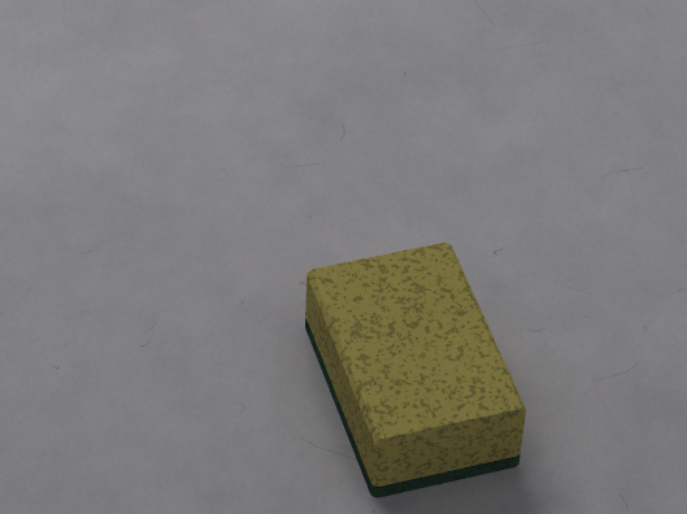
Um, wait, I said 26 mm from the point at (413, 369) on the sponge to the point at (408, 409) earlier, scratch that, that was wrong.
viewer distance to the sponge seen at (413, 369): 997 mm
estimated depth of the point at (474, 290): 1073 mm
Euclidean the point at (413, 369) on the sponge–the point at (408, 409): 20 mm
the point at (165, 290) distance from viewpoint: 1067 mm
